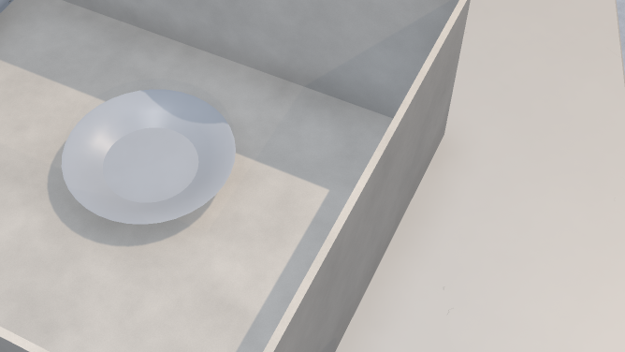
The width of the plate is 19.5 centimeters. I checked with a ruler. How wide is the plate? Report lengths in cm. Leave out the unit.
19.5
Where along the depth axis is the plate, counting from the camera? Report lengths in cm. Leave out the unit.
107.2
